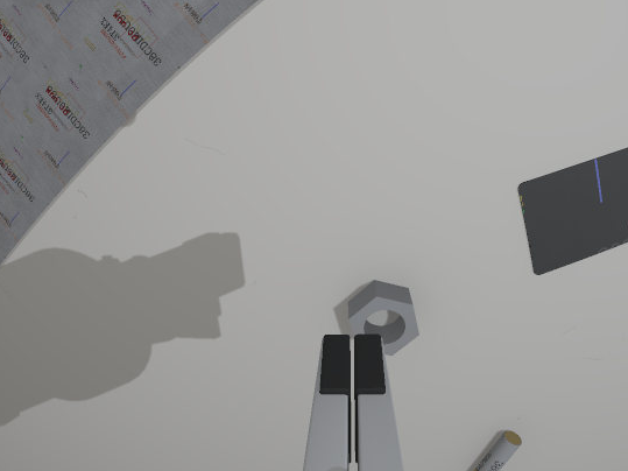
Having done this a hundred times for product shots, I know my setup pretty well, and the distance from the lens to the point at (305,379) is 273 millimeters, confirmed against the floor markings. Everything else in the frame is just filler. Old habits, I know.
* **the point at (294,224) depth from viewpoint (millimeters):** 235
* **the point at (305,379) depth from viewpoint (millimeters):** 273
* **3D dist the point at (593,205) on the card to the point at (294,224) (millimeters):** 154
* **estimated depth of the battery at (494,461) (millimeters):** 282
